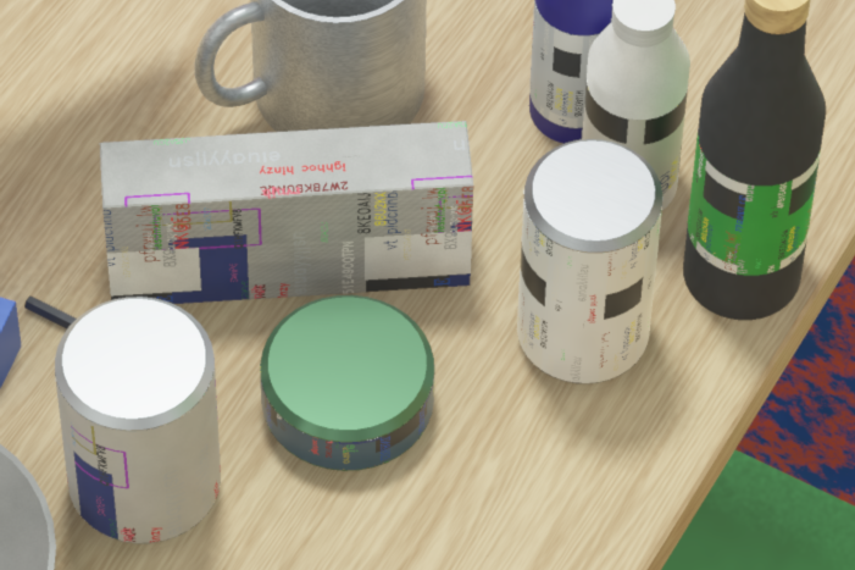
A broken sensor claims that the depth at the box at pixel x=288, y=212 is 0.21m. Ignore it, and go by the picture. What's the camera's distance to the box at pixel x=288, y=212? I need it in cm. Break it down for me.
True span: about 17.9 cm
Edge pixels: (105, 225), (472, 203)
Span in the image = sqrt((472 - 105)^2 + (225 - 203)^2) = 368 px
Focal length: about 4120 px
Distance from the camera = focal length * true span / span in the image = 4120 * 17.9 / 368 = 200.4 cm
